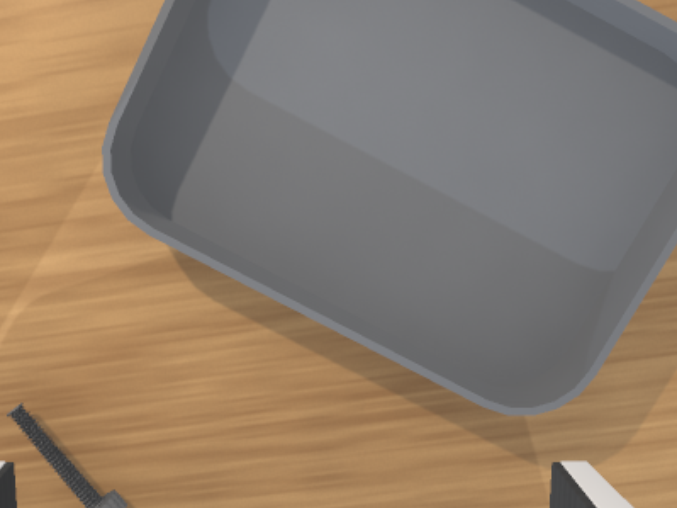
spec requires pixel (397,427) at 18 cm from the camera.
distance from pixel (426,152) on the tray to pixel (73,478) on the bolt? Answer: 14.3 cm
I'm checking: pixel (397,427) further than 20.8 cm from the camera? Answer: yep
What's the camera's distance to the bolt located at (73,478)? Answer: 23.8 cm
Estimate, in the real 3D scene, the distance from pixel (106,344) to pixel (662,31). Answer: 17.7 cm
